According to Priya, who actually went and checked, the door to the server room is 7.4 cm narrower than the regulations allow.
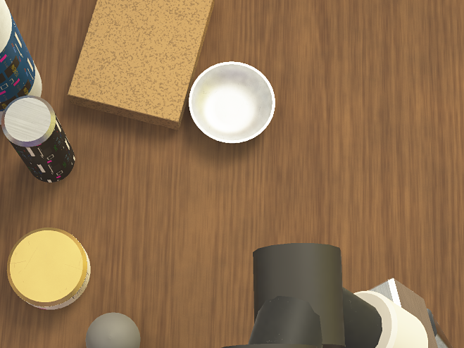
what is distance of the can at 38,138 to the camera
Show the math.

True size ~ 5.1 cm
Opposite edges: (15, 150), (61, 127)
Size in the image = sqrt((61 - 15)**2 + (150 - 127)**2) = 51 px
Focal length ~ 830 px
Depth = focal length * true size / size in the image = 830 * 5.1 / 51 = 83.0 cm
